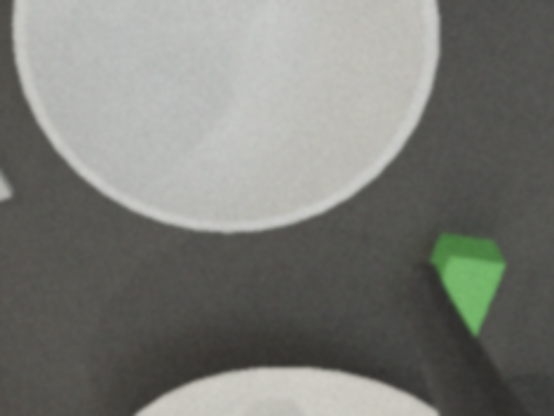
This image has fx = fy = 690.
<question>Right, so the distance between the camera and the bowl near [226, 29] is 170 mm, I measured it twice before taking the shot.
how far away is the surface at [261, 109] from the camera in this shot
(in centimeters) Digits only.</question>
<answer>18.1</answer>
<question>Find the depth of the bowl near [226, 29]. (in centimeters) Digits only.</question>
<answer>17</answer>
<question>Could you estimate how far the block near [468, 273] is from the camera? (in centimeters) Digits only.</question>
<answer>20.3</answer>
